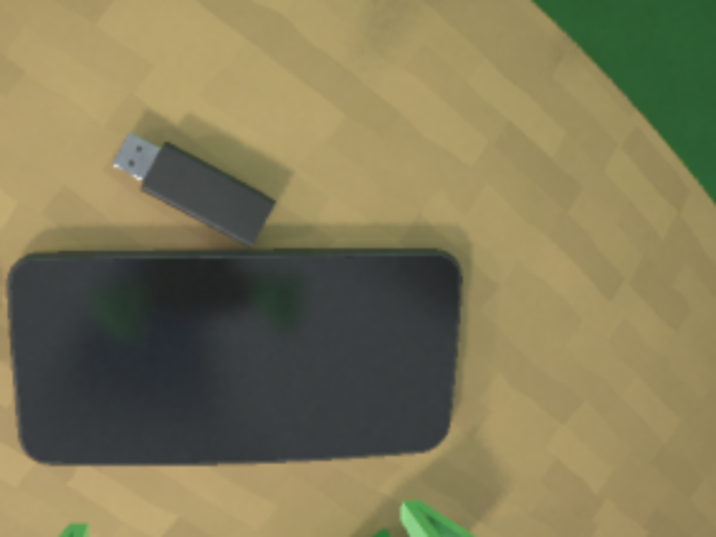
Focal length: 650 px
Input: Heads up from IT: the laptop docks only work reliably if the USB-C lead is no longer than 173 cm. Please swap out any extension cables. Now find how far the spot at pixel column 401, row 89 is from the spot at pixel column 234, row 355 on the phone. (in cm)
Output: 10.9
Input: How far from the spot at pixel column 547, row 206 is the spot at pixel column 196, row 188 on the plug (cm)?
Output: 13.5
